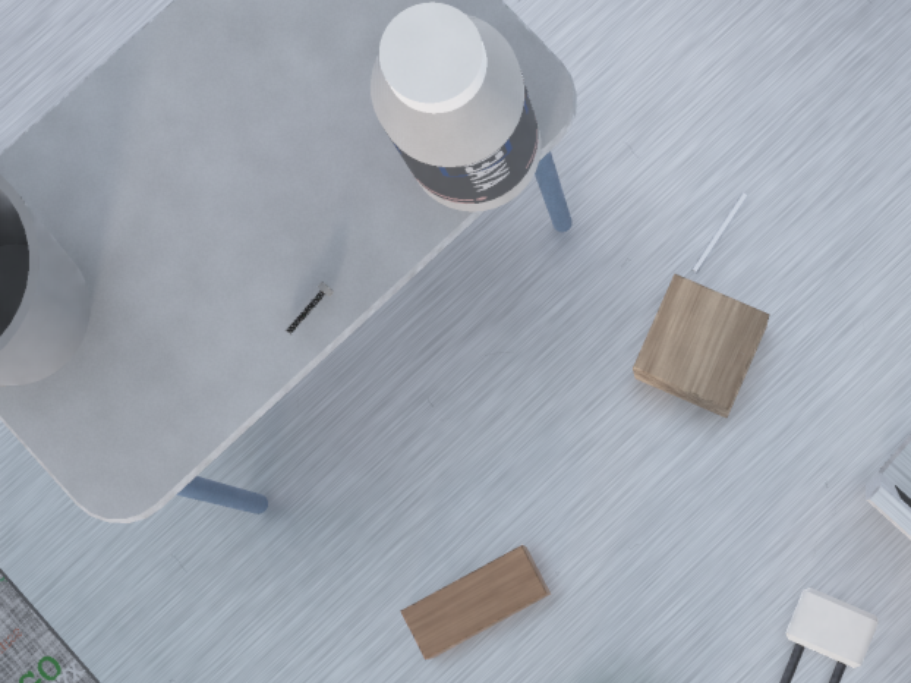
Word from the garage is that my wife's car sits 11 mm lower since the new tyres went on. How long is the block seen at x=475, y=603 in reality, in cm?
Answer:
5.8
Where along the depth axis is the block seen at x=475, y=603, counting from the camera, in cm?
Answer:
92.8
